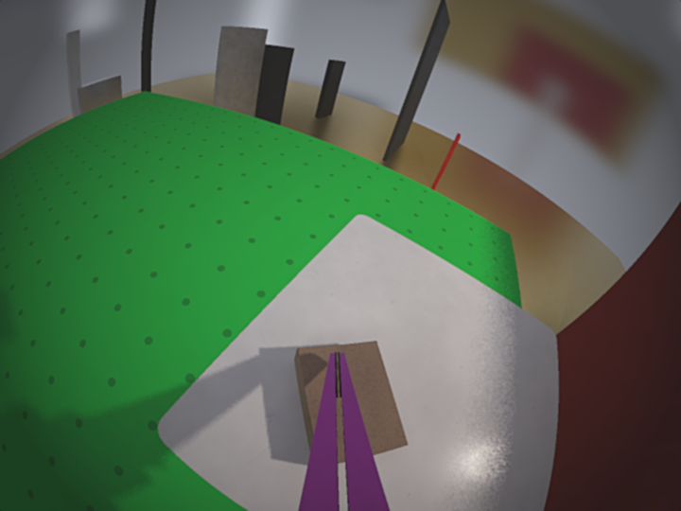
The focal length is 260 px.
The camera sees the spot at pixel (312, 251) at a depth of 28.1 centimetres.
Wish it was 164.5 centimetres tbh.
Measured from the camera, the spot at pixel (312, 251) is 28.1 centimetres away.
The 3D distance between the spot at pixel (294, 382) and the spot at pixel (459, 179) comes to 280.3 centimetres.
